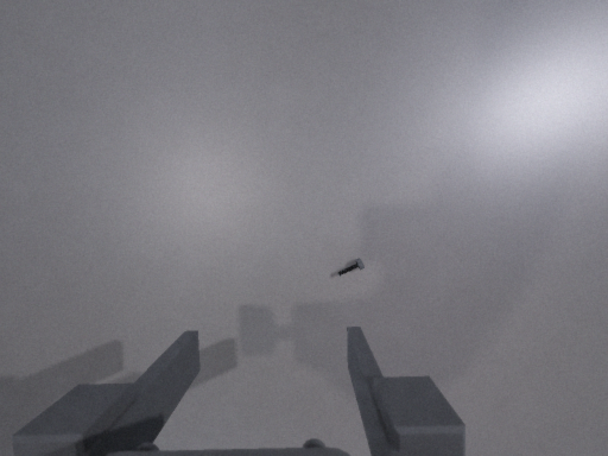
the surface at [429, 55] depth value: 18.9 cm
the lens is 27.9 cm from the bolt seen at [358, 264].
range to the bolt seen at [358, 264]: 27.9 cm
